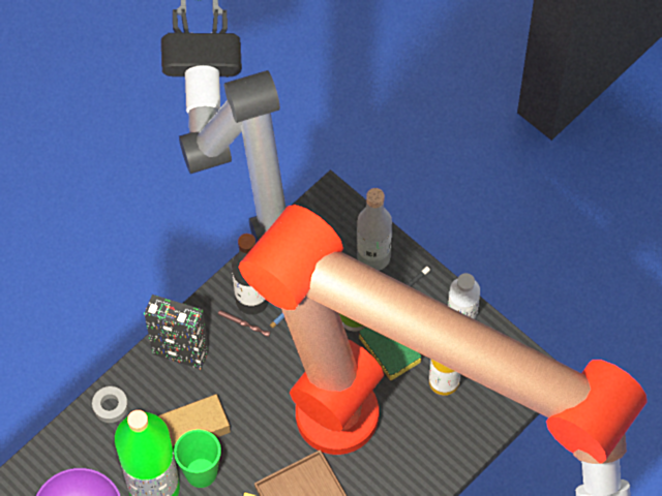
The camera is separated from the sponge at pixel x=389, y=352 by 3.54m.
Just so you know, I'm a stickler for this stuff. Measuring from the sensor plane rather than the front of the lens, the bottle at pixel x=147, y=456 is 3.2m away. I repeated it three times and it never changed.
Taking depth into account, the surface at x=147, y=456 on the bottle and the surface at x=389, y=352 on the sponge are 0.52m apart.
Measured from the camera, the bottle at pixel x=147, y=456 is 3.2m away.
